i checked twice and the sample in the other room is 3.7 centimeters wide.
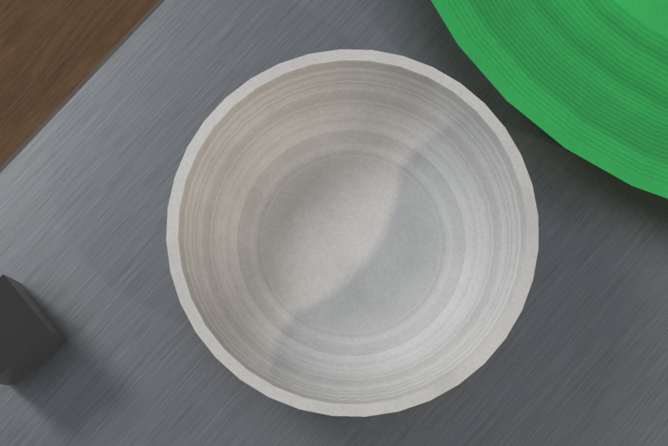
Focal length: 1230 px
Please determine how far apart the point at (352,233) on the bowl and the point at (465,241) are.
Approx. 3.1 centimeters.
